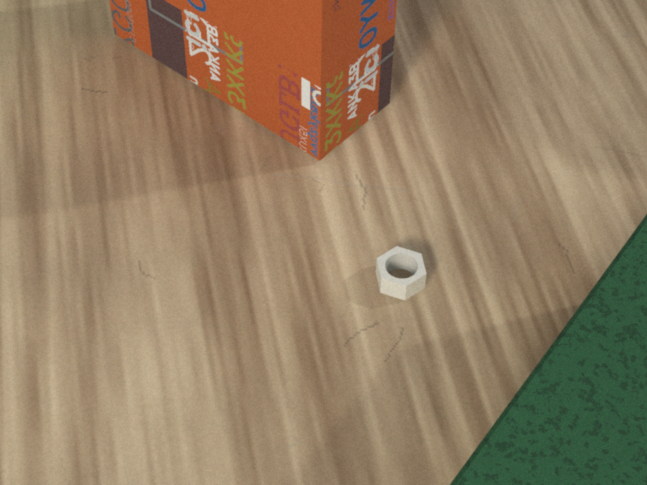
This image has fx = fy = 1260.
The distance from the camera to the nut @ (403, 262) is 27 centimeters.
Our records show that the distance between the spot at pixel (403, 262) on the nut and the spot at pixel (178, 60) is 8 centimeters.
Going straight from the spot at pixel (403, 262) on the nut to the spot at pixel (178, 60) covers 8 centimeters.
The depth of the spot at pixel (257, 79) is 29 centimeters.
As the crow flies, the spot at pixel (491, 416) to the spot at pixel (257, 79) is 10 centimeters.
